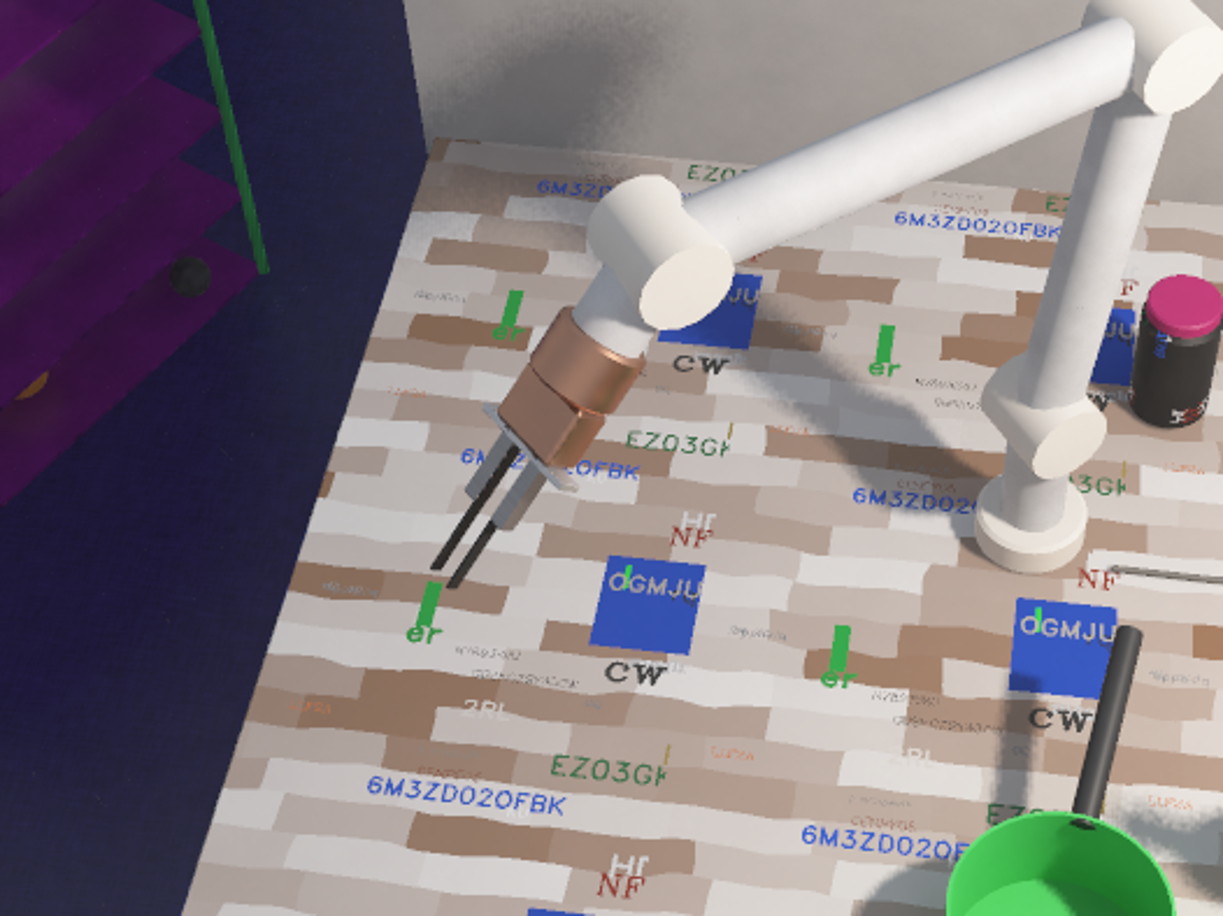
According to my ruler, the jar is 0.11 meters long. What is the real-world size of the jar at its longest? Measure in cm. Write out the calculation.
Physical size: about 11.0 cm (given)
There's nothing to calculate: the length is 11.0 cm.
